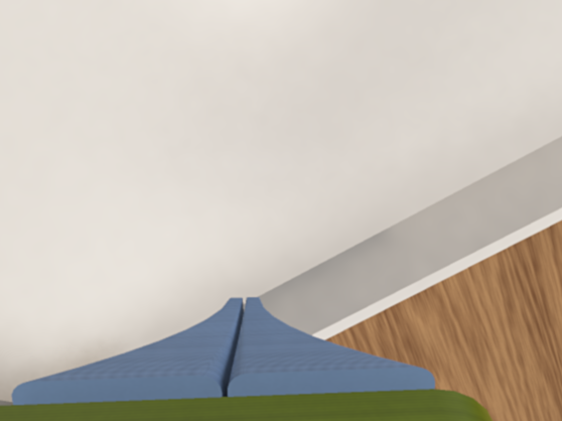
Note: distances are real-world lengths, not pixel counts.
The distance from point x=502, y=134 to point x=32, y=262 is 0.139 m.
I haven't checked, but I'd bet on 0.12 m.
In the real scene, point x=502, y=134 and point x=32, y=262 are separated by 0.139 m, point to point.
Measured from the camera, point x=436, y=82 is 0.155 m away.
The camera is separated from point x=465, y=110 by 0.158 m.
